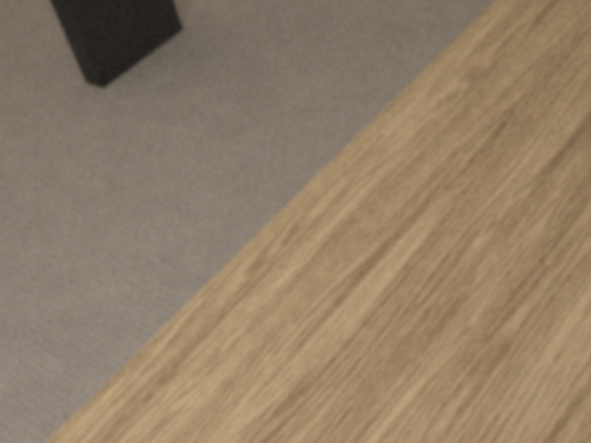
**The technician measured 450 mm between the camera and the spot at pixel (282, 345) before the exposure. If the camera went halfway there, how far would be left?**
225 mm

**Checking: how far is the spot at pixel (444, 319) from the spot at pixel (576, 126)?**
177 mm

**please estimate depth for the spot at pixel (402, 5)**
2026 mm

